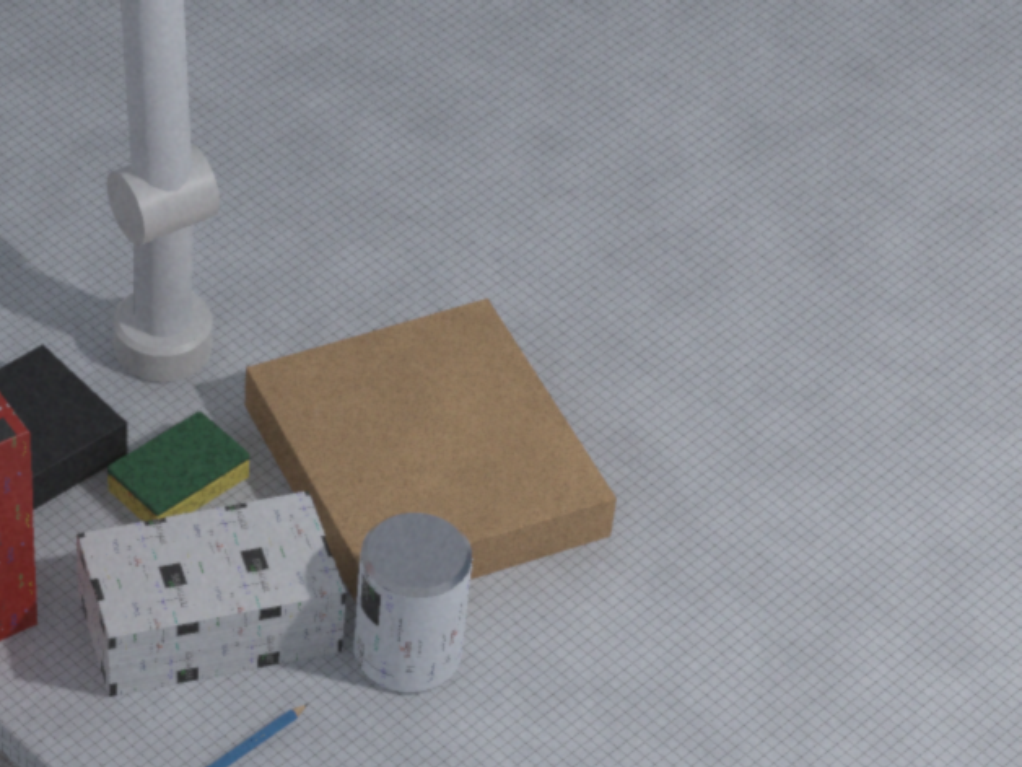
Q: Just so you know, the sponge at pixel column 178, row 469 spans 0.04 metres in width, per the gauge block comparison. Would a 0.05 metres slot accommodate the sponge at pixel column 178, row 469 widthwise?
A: Yes
